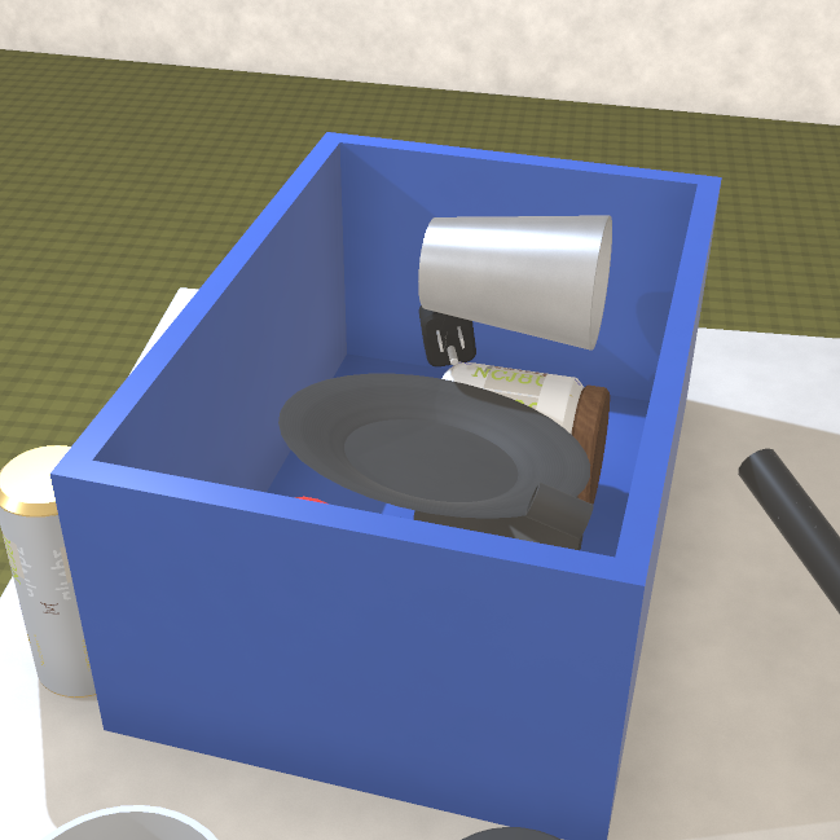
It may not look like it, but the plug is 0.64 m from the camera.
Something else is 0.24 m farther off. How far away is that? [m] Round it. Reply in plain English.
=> That comes to 0.88 m.
